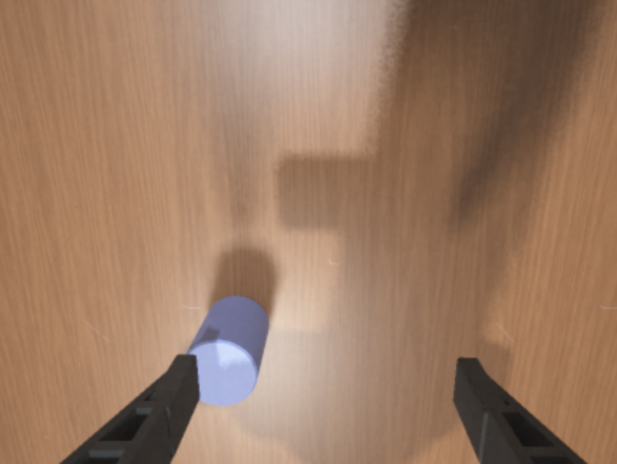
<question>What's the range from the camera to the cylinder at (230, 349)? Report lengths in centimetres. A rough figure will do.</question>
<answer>17</answer>
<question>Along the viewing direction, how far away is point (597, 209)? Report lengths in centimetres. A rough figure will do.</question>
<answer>19</answer>
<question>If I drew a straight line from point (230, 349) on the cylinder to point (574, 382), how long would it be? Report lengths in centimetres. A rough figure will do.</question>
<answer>17</answer>
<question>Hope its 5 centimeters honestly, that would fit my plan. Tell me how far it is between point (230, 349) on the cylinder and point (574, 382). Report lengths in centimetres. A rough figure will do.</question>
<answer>17</answer>
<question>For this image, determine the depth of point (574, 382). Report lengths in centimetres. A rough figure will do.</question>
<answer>21</answer>
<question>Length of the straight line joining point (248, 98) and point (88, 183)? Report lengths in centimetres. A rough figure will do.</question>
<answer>8</answer>
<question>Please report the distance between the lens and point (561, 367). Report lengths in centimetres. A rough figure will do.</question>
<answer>21</answer>
